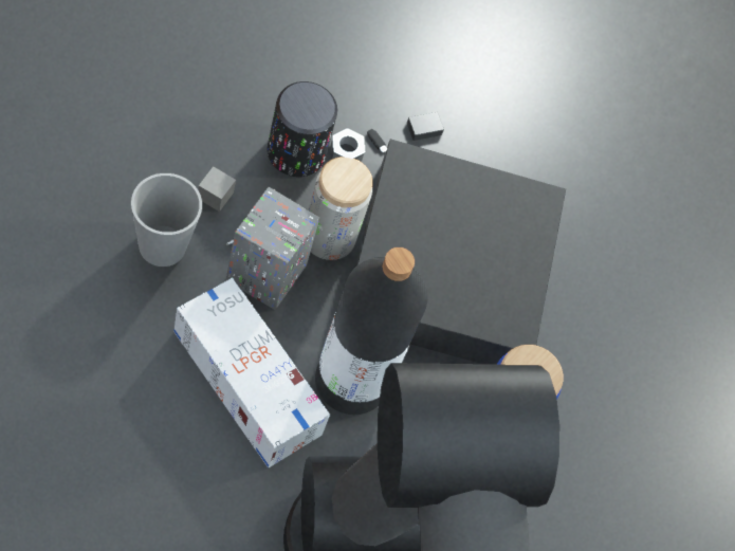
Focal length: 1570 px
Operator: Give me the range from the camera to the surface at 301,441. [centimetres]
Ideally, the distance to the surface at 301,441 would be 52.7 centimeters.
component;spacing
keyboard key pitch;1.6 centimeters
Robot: 177.7cm.
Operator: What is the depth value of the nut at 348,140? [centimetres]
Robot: 198.4cm.
